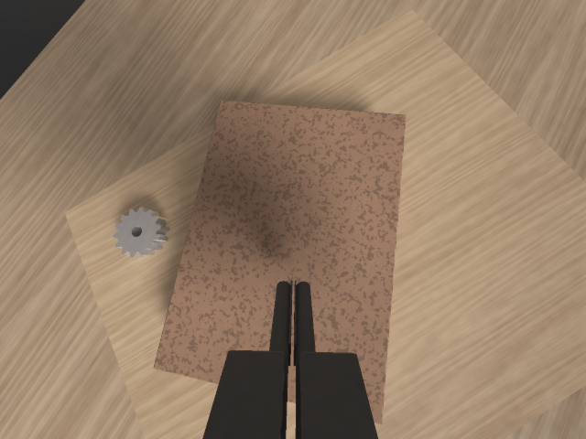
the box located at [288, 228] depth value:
0.124m
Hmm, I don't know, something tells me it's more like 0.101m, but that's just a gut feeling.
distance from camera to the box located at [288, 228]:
0.124m
